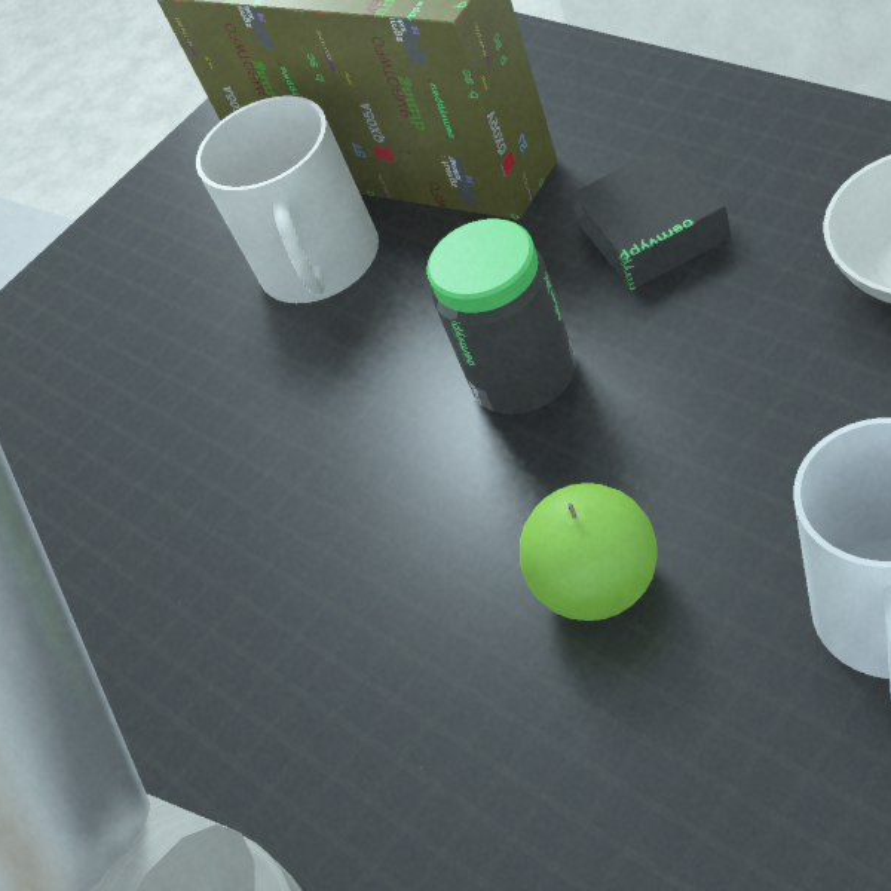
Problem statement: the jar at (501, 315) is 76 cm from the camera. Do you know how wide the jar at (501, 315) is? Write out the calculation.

Depth ≈ 76.0 cm (from the question)
Edges: (447, 334), (556, 298)
Size in the image = √((556 - 447)² + (334 - 298)²) = 115 px
Focal length ≈ 1340 px
Actual size = depth · size in the image / focal length = 76.0 · 115 / 1340 = 6.5 cm
